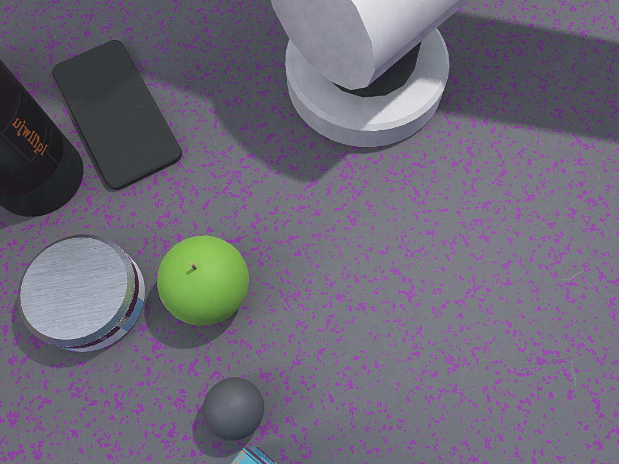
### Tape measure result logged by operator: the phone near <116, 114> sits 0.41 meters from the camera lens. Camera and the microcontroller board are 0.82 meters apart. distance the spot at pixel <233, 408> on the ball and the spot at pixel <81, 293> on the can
0.116 meters

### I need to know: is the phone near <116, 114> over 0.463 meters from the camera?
No.

